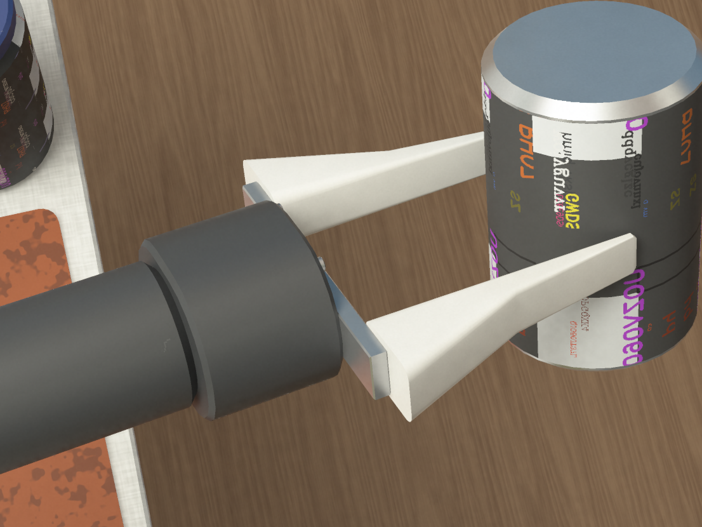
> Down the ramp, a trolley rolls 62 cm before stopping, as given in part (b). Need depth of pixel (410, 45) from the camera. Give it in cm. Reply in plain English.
Somewhere near 191.1 cm.
